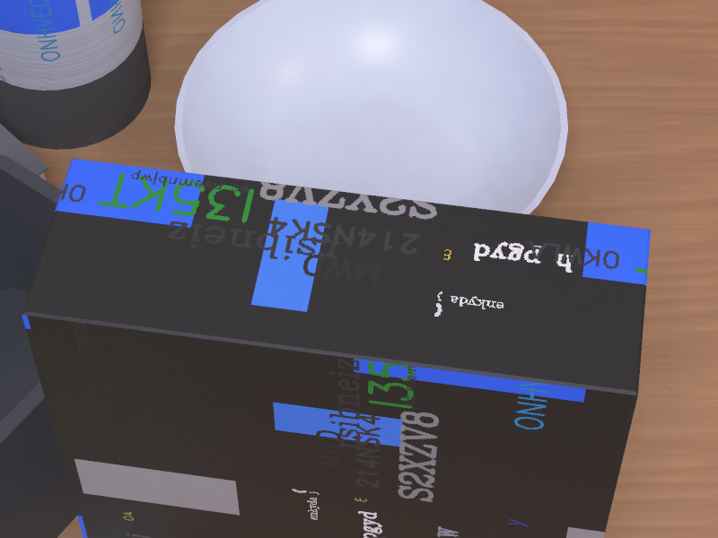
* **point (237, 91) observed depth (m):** 0.793
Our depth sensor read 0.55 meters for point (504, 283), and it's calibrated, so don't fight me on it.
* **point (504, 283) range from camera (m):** 0.55
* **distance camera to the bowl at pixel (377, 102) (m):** 0.885
